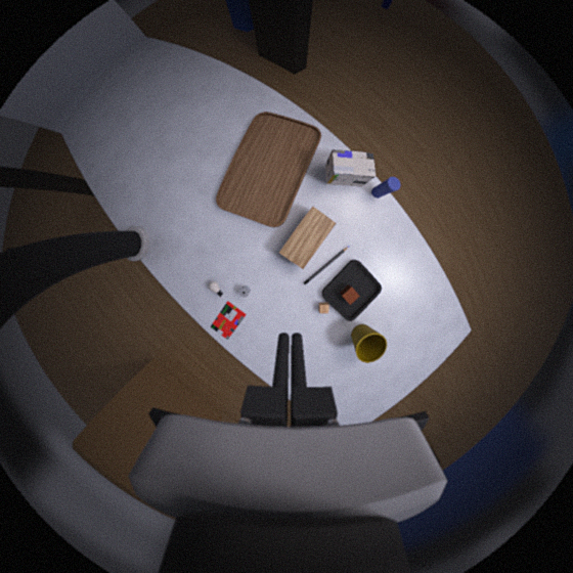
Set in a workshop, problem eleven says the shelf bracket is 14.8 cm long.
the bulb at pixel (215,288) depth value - 43.9 cm.
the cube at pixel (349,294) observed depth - 42.6 cm.
